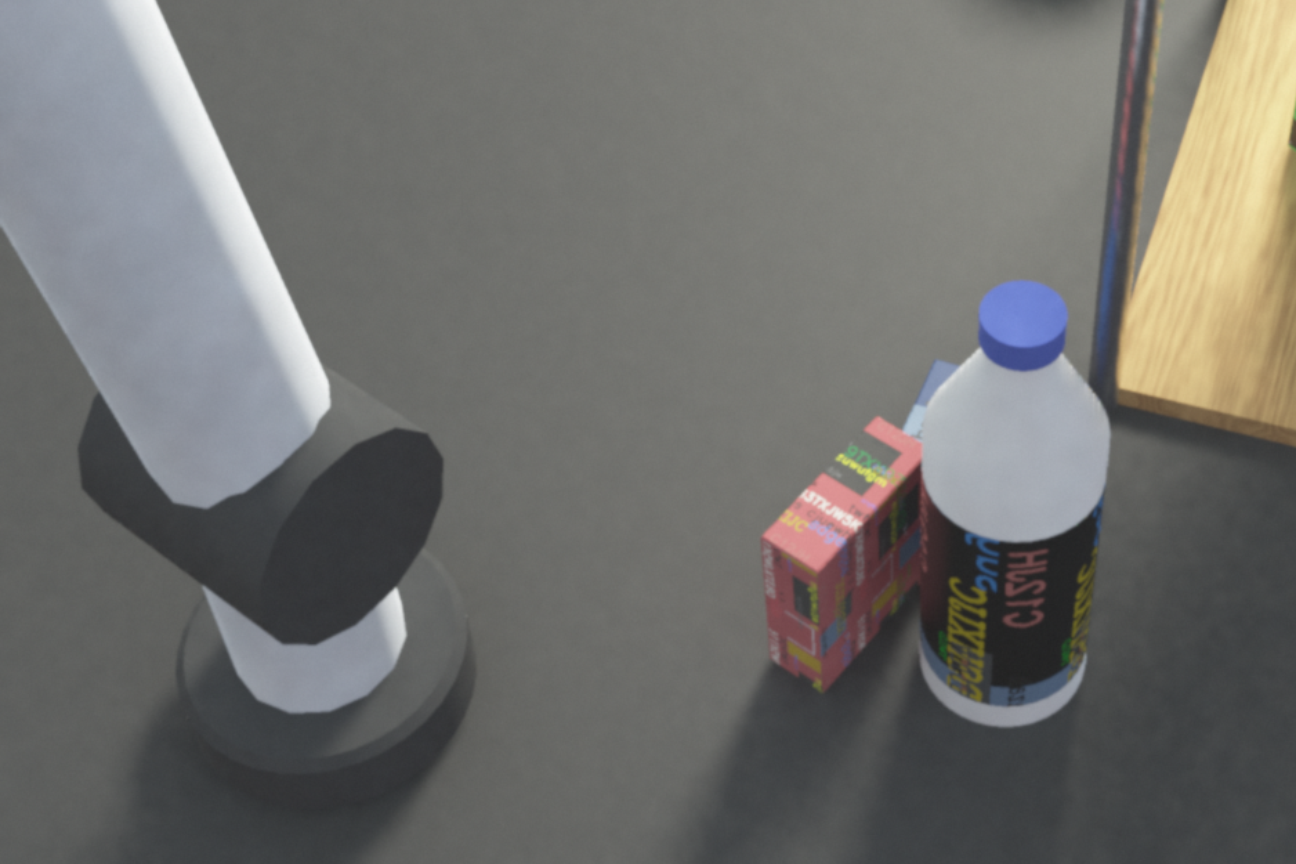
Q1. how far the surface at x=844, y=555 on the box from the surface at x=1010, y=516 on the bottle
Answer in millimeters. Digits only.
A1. 92

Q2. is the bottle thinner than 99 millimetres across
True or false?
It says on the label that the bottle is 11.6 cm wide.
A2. False.

